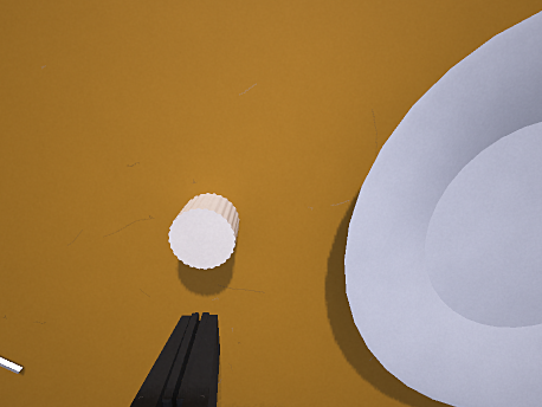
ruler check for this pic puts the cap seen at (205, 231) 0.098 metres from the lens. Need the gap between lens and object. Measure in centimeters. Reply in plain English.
The z-distance from the camera to the cap seen at (205, 231) is 9.8 centimetres.
